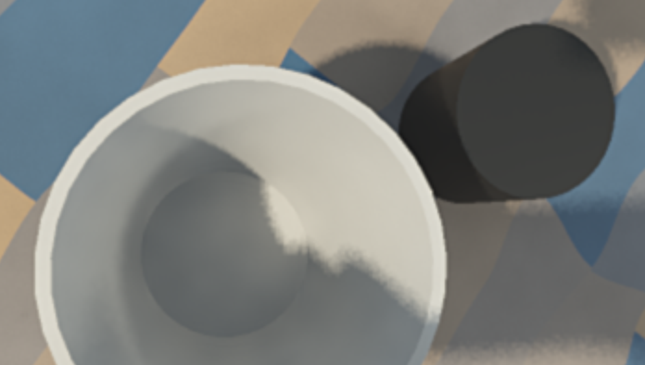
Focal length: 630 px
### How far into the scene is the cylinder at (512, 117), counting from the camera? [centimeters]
18.7

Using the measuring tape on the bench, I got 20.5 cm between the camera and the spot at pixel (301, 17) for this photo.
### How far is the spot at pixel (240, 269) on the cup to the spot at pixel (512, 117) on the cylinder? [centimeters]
8.9

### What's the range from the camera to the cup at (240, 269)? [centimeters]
19.2

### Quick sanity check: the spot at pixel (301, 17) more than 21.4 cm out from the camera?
no

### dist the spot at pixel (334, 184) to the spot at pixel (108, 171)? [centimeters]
5.7

